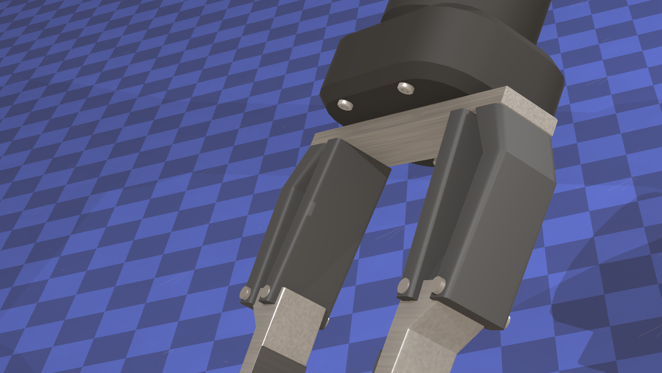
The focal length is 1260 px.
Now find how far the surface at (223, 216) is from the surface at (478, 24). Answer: Around 69.6 centimeters.
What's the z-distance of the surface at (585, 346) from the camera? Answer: Around 76.3 centimeters.
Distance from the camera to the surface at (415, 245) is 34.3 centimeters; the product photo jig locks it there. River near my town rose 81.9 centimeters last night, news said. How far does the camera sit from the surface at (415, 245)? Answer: 34.3 centimeters.
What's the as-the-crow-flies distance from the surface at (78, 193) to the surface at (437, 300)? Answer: Around 87 centimeters.
